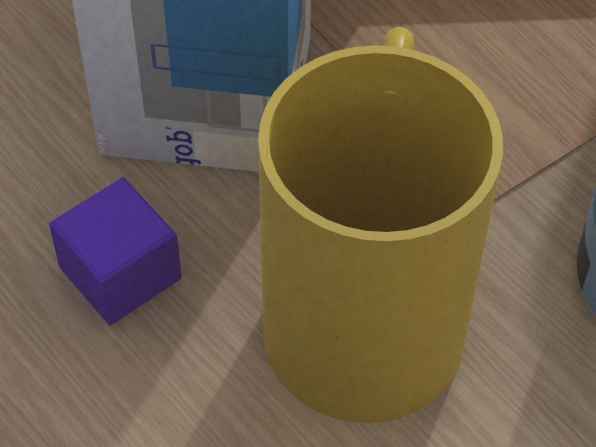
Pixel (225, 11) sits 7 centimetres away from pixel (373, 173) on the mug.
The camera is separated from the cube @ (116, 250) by 49 centimetres.
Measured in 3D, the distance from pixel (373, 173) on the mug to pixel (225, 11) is 7 centimetres.
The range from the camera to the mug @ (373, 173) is 48 centimetres.
